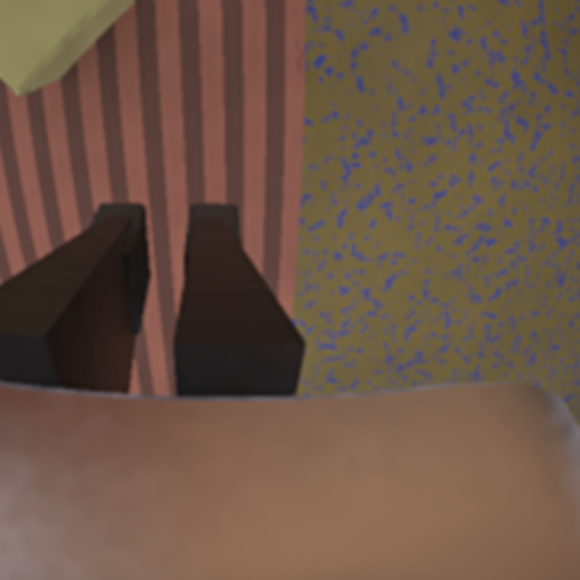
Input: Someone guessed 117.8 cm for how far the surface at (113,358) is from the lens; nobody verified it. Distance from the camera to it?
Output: Approximately 7.1 cm
